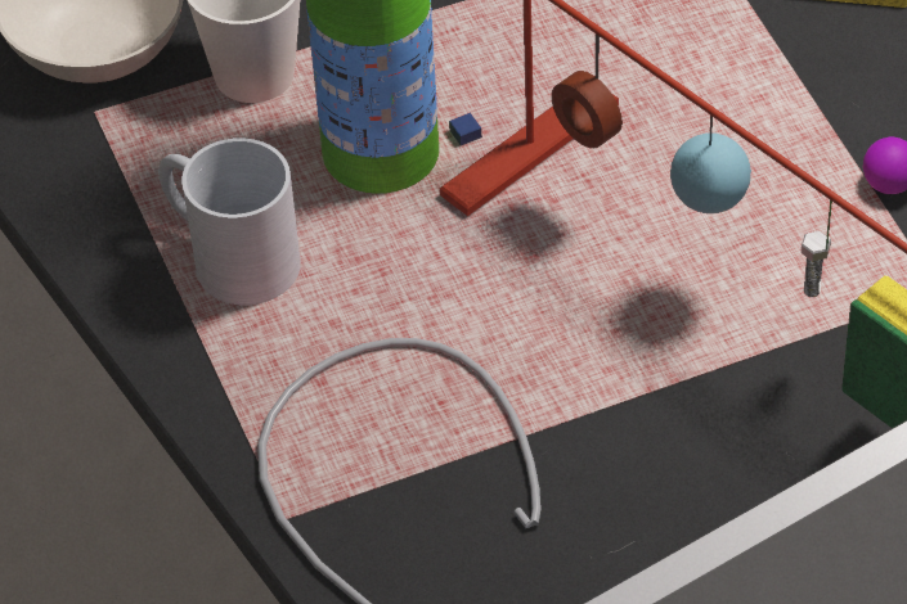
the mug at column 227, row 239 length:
0.12 m.
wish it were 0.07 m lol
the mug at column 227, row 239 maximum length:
0.12 m.
